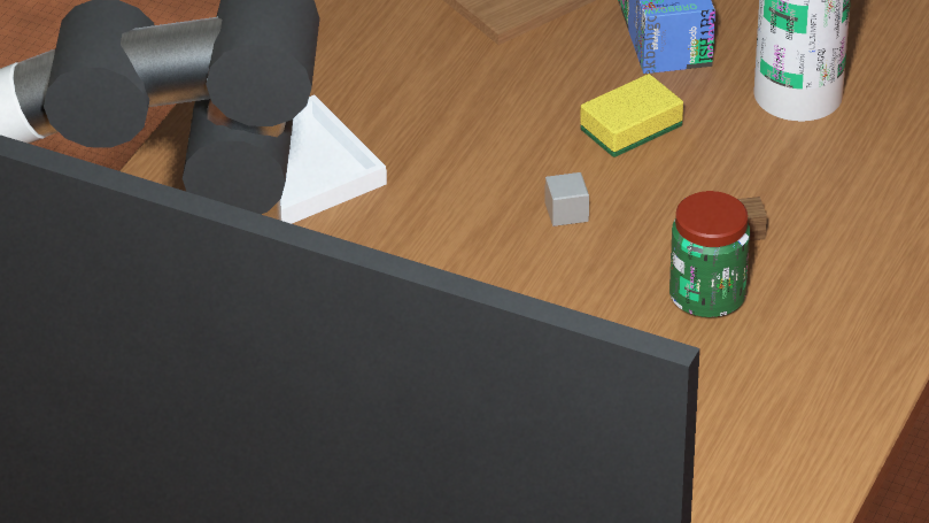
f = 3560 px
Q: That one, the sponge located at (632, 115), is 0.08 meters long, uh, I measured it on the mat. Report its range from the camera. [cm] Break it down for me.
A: True span ≈ 8.0 cm (your figure)
Endpoints: (588, 135), (674, 95)
Span in the image = sqrt((674 - 588)^2 + (135 - 95)^2) = 95 px
Distance = focal length * true span / span in the image = 3560 * 8.0 / 95 = 299.8 cm
